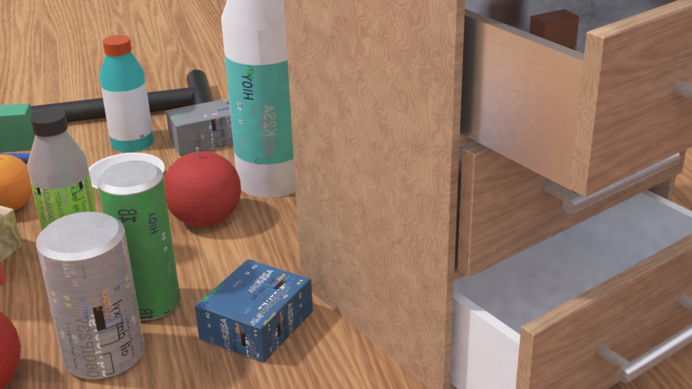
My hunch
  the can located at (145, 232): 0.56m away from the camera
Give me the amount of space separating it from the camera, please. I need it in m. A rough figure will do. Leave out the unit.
0.77
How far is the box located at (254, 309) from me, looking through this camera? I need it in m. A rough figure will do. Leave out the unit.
0.77
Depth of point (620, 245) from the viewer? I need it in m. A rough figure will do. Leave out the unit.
0.86
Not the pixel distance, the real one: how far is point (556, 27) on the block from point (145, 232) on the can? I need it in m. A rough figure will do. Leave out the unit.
0.36
